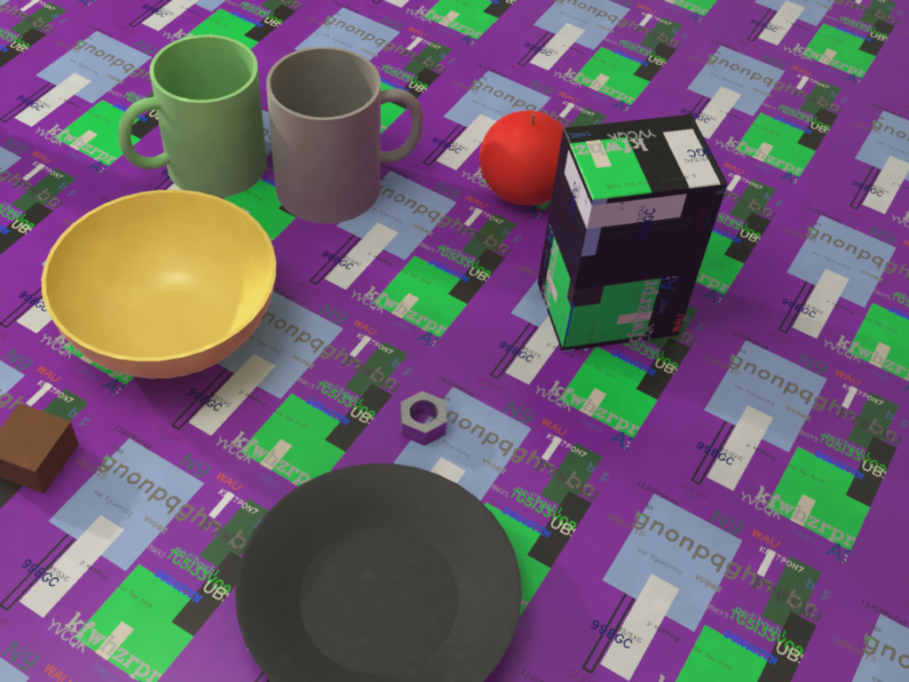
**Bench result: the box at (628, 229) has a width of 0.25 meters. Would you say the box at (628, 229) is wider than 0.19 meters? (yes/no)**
yes

